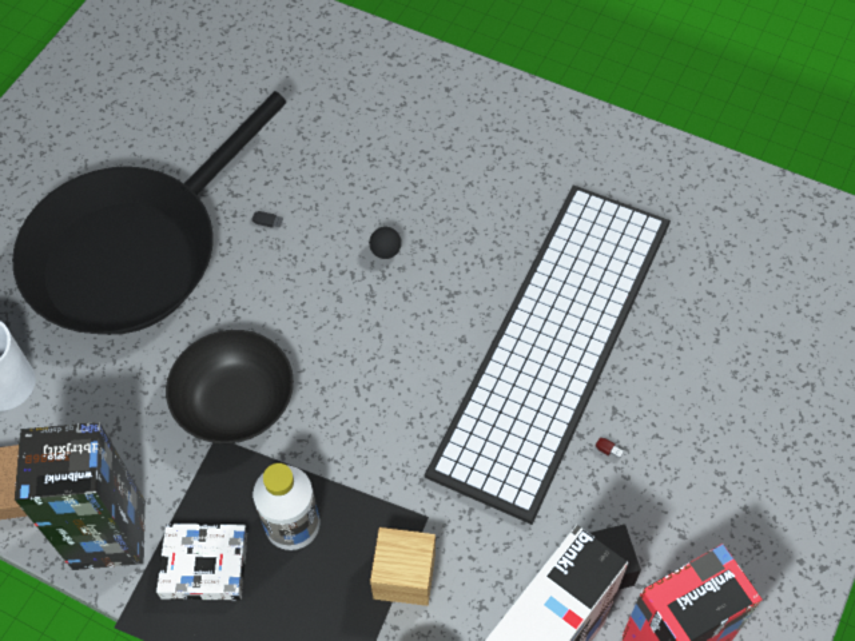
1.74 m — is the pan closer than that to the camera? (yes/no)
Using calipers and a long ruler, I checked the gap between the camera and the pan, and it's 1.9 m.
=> No.
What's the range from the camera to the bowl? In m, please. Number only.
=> 1.77
